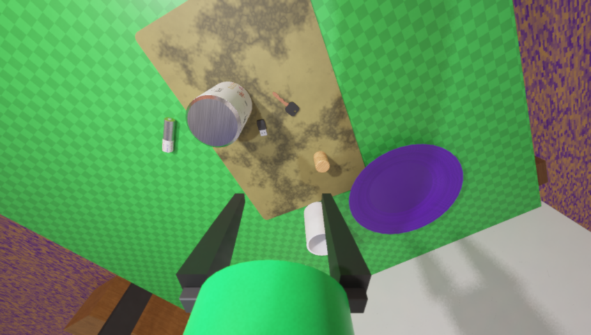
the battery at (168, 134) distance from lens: 39.6 centimetres
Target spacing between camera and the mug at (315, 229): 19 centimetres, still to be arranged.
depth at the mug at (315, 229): 43.7 centimetres
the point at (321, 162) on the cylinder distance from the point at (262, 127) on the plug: 12.8 centimetres
